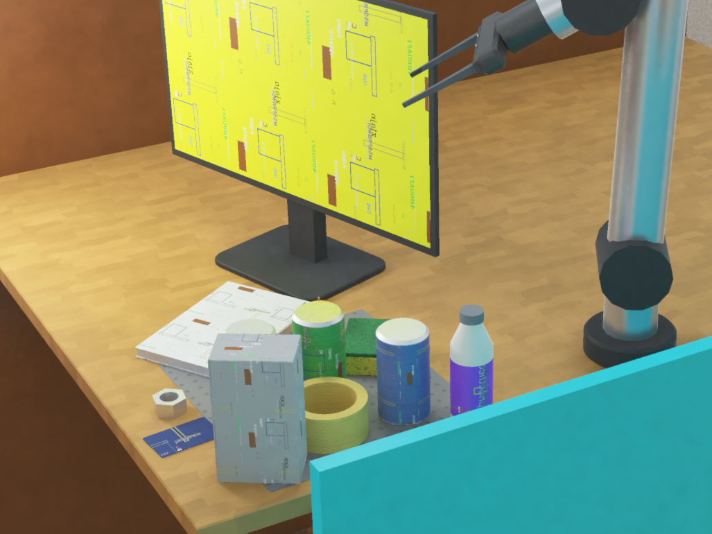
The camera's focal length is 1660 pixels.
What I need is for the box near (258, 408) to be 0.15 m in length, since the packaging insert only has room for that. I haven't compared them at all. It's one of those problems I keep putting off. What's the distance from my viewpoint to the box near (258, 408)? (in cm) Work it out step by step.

Physical span ≈ 17.8 cm
Opposite edges: (253, 334), (261, 483)
Apparent span = √((261 − 253)² + (483 − 334)²) = 149 px
Depth = focal length × physical span ÷ apparent span = 1660 × 17.8 ÷ 149 = 198.3 cm
